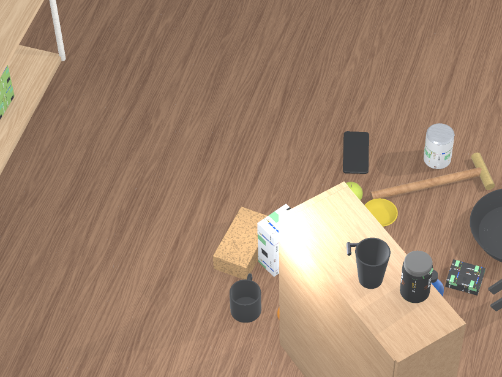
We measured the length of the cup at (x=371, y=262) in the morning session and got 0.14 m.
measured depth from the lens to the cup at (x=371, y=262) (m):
4.07
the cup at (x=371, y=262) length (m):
0.14
